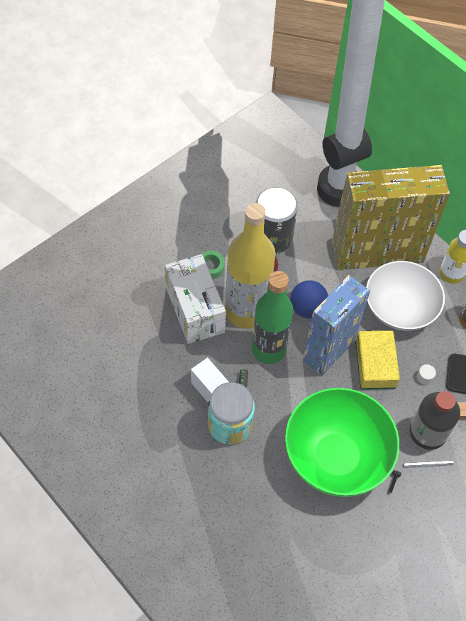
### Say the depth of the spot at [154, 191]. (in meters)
1.83m

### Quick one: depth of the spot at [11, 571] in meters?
2.28m

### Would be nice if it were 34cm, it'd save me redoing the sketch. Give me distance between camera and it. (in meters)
2.28m

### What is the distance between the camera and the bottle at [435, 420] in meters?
1.51m

